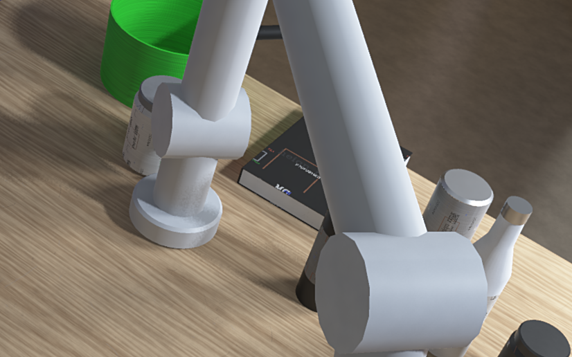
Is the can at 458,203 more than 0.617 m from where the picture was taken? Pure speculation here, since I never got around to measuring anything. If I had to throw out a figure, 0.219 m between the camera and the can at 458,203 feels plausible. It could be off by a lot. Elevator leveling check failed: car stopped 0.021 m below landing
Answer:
yes
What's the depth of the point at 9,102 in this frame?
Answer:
Its depth is about 1.388 m.
